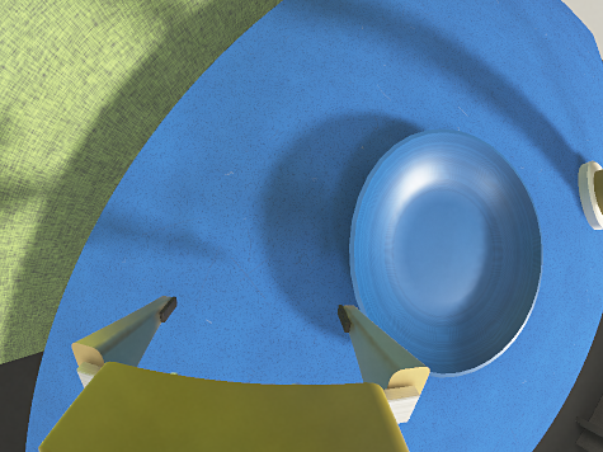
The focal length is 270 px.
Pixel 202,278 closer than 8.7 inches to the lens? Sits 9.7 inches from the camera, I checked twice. no
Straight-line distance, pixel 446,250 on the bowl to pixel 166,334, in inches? It comes to 12 inches.
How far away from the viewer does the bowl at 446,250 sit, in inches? It's 9.9 inches away.
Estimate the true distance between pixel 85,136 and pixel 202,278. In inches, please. Straight line: 20.1 inches.
